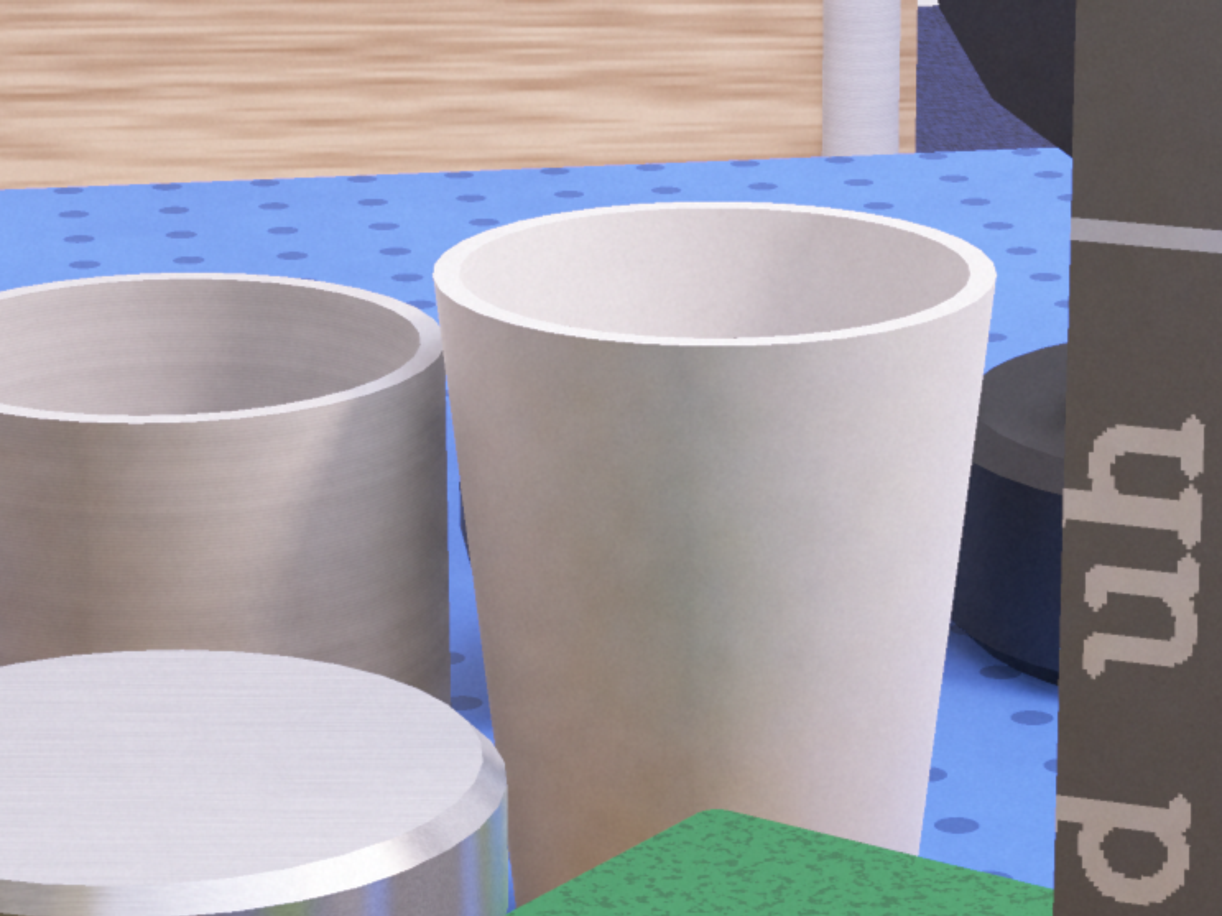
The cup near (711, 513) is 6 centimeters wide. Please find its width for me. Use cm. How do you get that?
True size = 6.0 cm (as stated)
There's nothing to calculate: the width is 6.0 cm.
